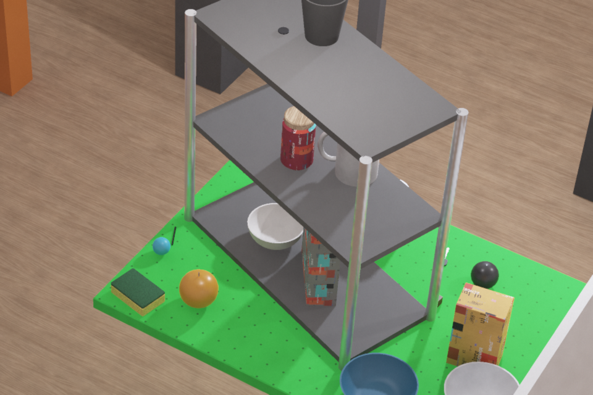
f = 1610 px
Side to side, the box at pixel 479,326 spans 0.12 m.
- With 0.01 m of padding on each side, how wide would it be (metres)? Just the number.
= 0.14
